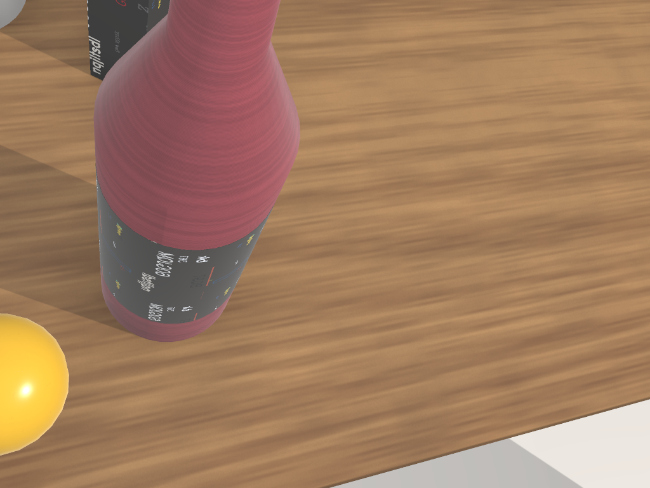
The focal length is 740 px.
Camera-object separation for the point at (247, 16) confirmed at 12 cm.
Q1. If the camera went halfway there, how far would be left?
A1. 6 cm

